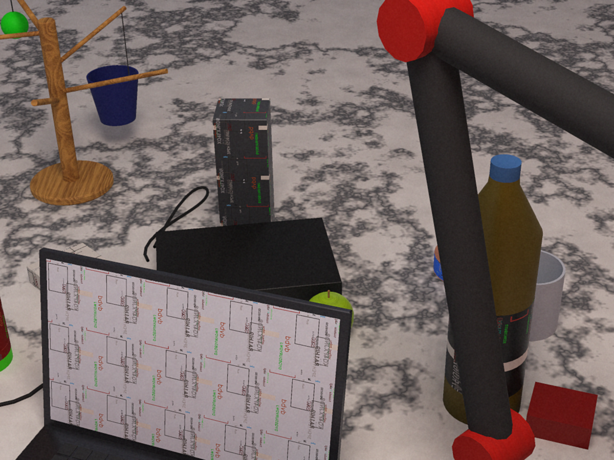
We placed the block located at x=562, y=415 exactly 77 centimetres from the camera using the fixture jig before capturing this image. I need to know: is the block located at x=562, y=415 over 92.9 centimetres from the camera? no
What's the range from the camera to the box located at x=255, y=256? 95.3 centimetres
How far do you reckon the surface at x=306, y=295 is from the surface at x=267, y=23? 79.9 centimetres
